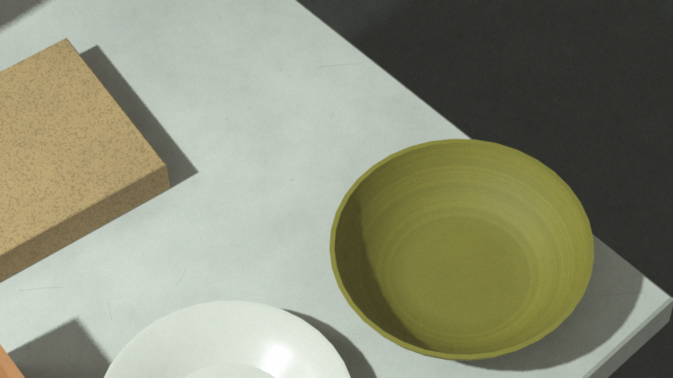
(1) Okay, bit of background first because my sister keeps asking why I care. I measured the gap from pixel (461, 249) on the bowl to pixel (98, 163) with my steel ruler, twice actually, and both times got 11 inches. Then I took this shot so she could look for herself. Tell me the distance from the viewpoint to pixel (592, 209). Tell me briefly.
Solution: Pixel (592, 209) sits 99.8 inches from the camera.
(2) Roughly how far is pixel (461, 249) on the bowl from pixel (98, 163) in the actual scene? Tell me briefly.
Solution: A string stretched from pixel (461, 249) on the bowl to pixel (98, 163) would measure 11 inches.
